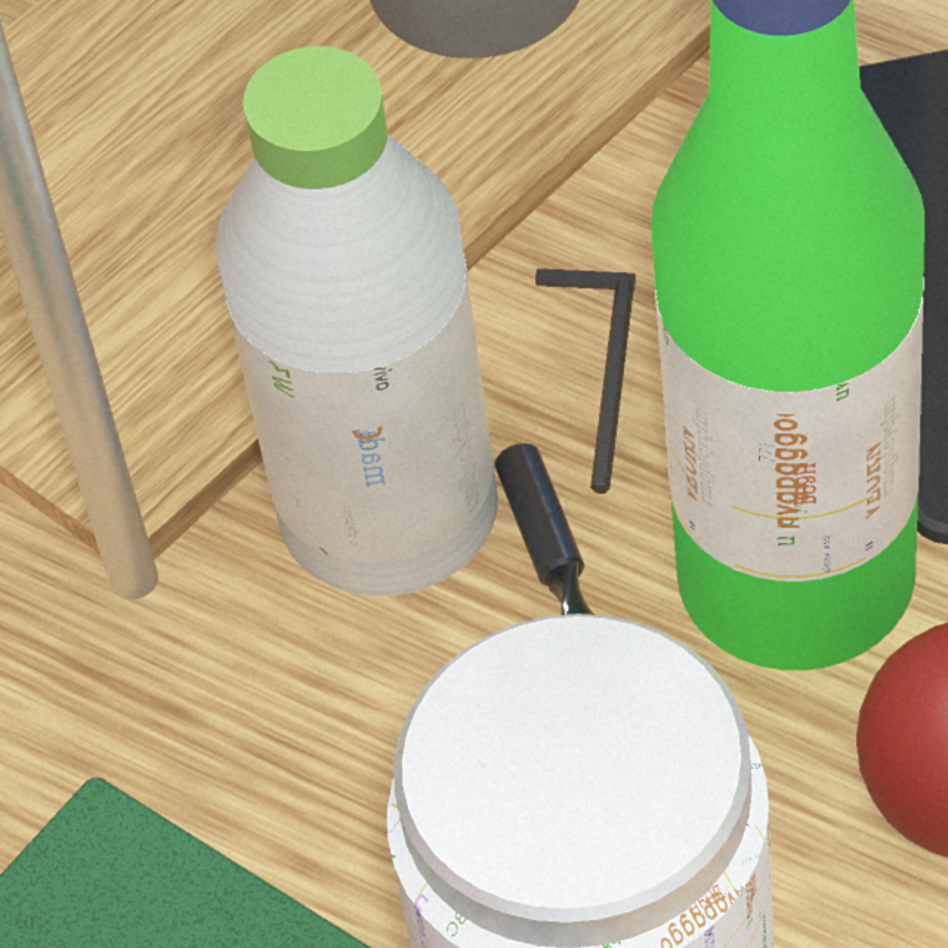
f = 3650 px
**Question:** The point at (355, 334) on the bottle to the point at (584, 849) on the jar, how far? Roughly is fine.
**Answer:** 6 inches

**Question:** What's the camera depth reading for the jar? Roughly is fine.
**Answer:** 28 inches

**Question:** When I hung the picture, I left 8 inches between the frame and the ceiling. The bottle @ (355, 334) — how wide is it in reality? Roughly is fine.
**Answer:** 2 inches

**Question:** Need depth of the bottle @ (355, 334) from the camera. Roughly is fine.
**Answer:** 32 inches

